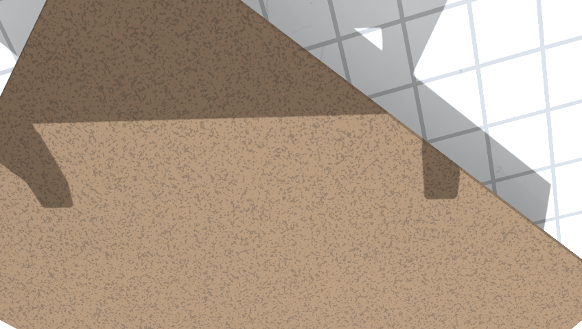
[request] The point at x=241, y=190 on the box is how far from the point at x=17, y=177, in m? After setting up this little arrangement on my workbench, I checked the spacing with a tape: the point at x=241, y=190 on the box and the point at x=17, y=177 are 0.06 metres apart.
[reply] It's 0.06 metres, as stated.
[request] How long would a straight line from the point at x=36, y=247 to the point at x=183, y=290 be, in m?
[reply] Straight line: 0.04 metres.
